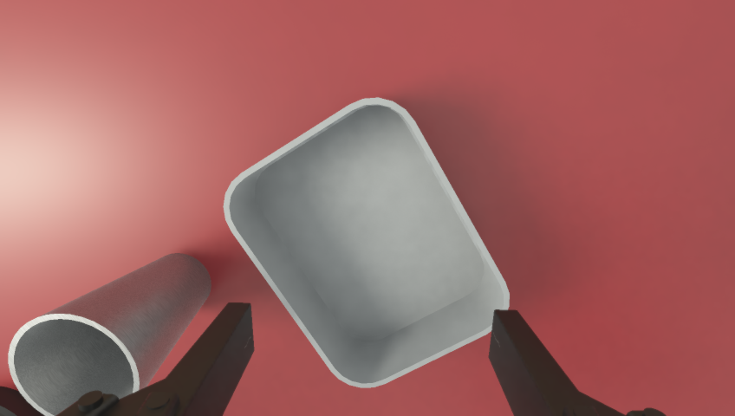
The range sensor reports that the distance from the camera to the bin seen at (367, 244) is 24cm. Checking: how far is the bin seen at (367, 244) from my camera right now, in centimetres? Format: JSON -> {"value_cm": 24}
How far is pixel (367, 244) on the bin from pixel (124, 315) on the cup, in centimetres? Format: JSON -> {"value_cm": 13.1}
